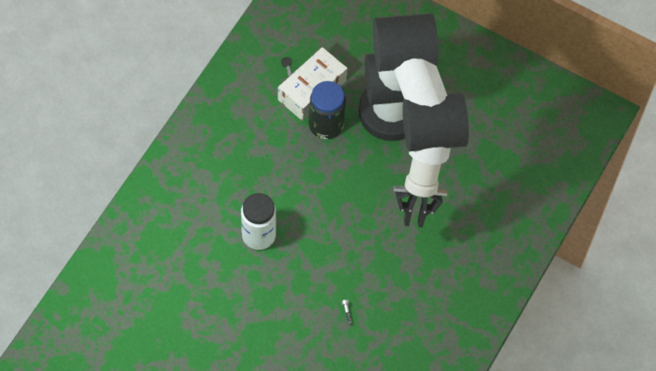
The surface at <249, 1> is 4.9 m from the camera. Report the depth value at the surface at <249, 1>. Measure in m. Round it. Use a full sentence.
The surface at <249, 1> has a depth from the camera of 4.9 m.
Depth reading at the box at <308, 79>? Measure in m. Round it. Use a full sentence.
The box at <308, 79> has a depth from the camera of 3.7 m.
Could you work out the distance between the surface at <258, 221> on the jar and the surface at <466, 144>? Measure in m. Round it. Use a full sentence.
Going straight from the surface at <258, 221> on the jar to the surface at <466, 144> covers 0.4 m.
